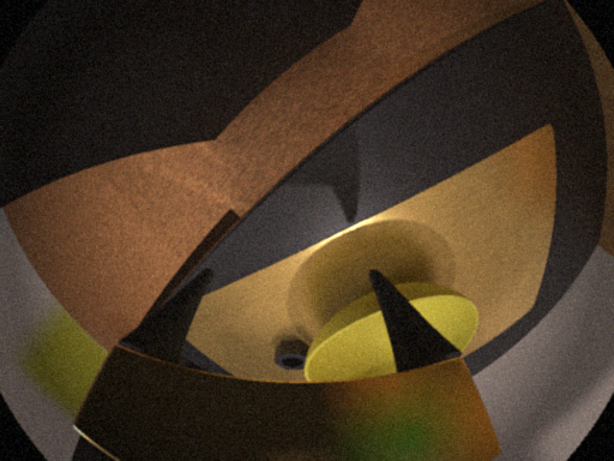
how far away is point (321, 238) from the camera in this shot 171 mm.
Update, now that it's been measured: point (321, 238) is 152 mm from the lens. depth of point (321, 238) 152 mm.
